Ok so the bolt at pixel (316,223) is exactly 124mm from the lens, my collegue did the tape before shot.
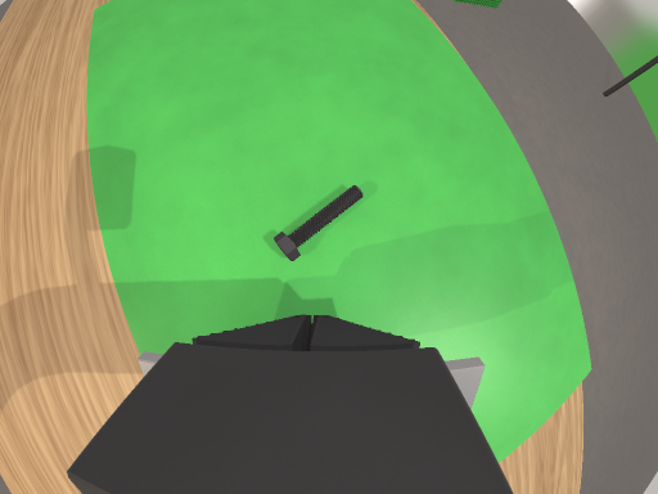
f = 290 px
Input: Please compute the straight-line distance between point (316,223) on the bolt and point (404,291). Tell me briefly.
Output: Straight line: 52mm.
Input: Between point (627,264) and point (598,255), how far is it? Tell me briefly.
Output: It comes to 458mm.
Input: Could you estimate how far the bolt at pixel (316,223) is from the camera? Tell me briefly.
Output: It's 124mm away.
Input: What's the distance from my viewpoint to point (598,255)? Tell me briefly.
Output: 1106mm.
